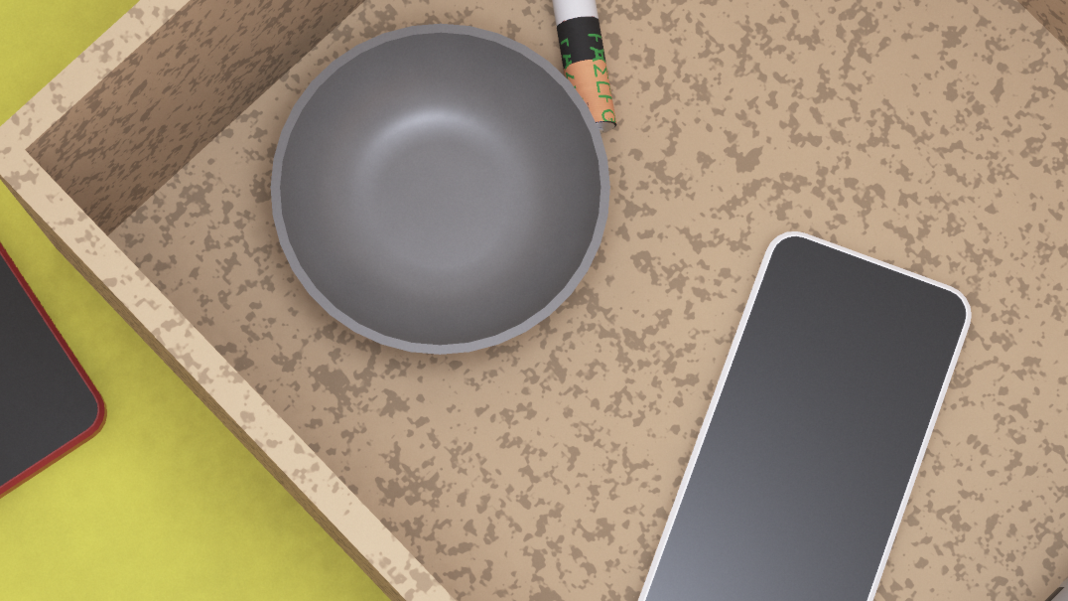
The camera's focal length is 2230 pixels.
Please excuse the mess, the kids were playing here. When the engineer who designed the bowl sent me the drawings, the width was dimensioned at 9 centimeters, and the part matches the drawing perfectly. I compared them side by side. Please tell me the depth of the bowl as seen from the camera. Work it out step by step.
True size ≈ 9.0 cm (given)
Edges: (322, 306), (558, 70)
Size in the image = √((558 - 322)² + (306 - 70)²) = 334 px
Distance = focal length × true size / size in the image = 2230 × 9.0 / 334 = 60.1 cm
